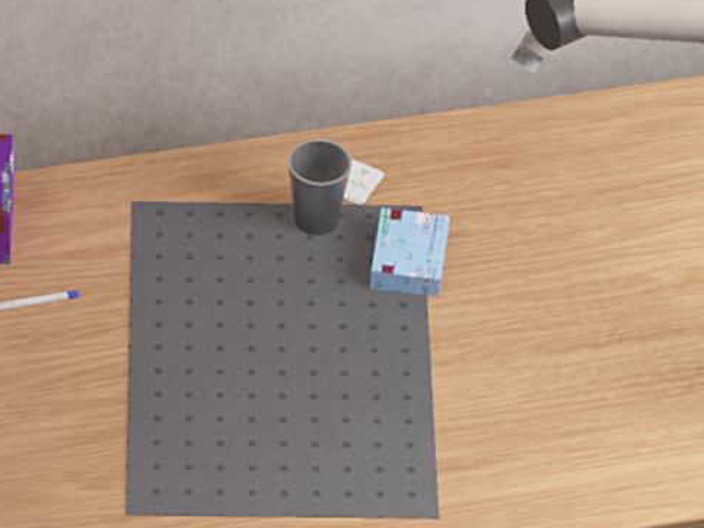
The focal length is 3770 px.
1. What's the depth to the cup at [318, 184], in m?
3.8
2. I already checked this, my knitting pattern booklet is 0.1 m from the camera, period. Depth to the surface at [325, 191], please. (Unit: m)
3.8
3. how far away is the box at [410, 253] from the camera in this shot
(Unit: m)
3.8
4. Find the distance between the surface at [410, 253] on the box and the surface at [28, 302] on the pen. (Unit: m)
0.4
